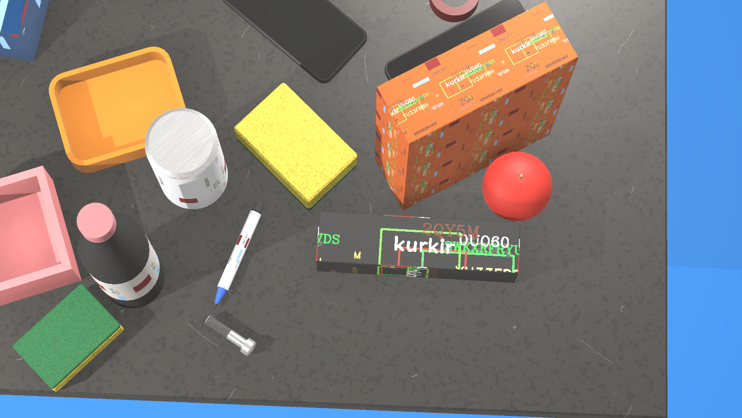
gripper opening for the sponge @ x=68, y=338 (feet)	0.2
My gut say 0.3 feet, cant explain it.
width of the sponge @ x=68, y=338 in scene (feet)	0.2
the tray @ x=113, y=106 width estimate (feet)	0.4
